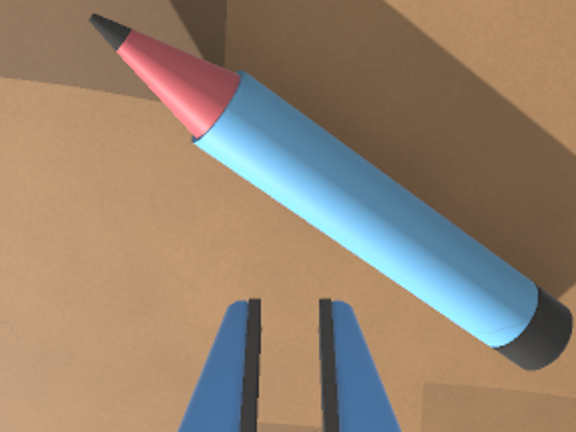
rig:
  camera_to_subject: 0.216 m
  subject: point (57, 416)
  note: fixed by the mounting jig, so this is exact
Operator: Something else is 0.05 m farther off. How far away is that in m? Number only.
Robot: 0.266
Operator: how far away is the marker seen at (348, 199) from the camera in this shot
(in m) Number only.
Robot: 0.172
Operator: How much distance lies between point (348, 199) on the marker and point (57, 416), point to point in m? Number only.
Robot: 0.092
